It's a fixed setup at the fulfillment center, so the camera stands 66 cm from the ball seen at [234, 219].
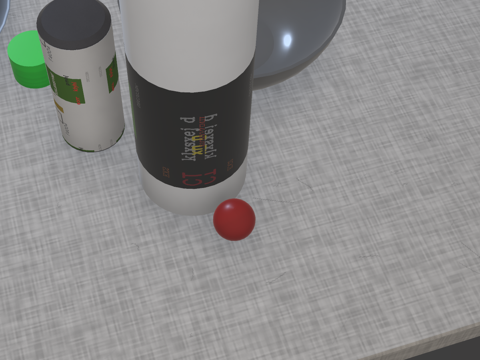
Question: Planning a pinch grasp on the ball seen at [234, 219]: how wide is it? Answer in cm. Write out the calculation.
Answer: Depth = 66.0 cm, as given
Edge pixels: (213, 219), (255, 219)
Span in the image = 255 − 213 = 42 px
Focal length ≈ 850 px
Actual span = depth × span in the image ÷ focal length = 66.0 × 42 ÷ 850 = 3.3 cm
